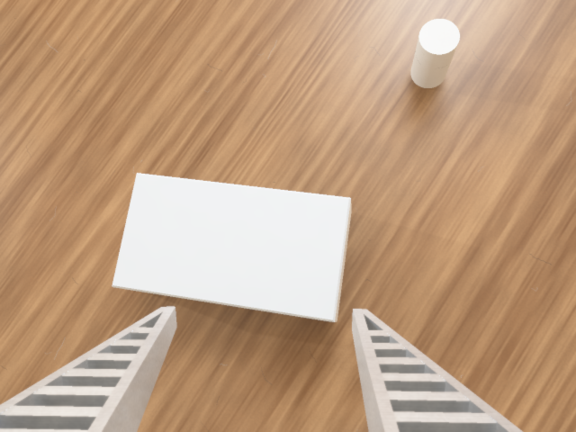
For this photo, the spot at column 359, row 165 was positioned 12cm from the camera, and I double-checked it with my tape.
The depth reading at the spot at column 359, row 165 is 12cm.
